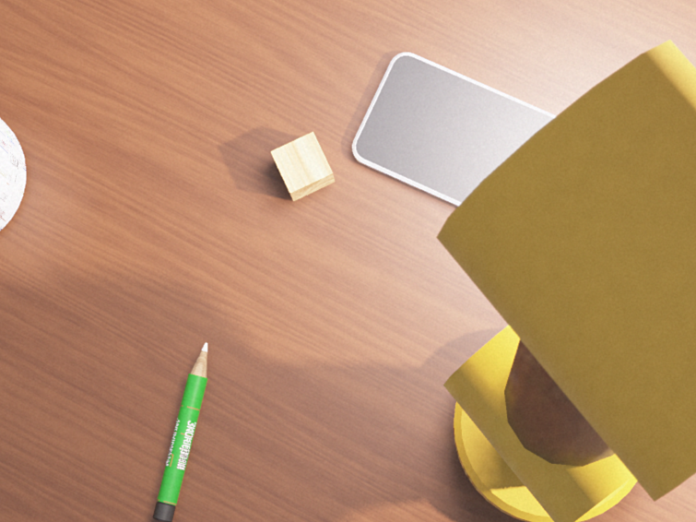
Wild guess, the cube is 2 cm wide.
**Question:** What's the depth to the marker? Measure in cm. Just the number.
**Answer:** 122

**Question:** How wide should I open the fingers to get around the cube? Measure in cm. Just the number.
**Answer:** 3

